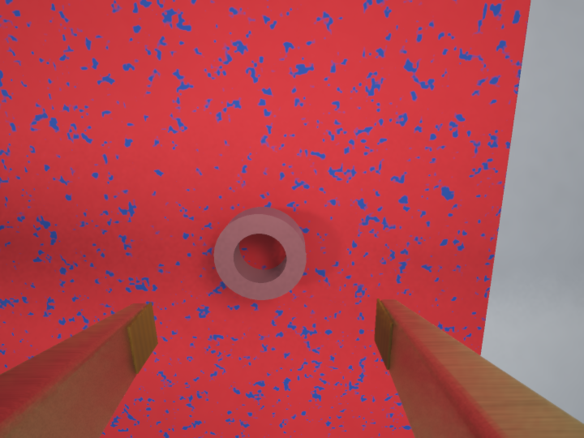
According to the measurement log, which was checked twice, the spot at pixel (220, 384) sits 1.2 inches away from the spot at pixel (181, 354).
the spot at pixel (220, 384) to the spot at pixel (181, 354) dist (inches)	1.2
